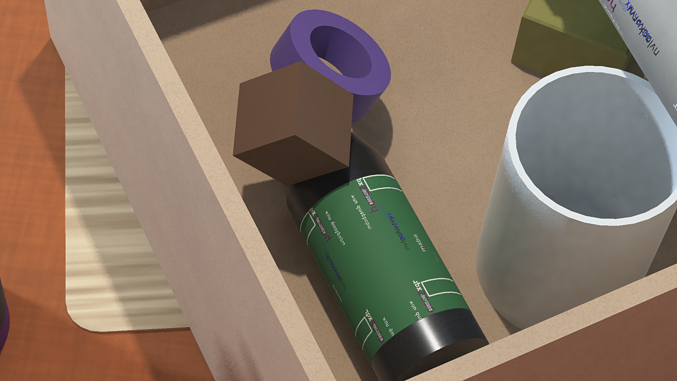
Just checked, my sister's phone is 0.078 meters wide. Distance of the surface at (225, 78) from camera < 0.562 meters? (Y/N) N
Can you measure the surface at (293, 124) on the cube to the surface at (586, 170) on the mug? roughly 0.144 meters
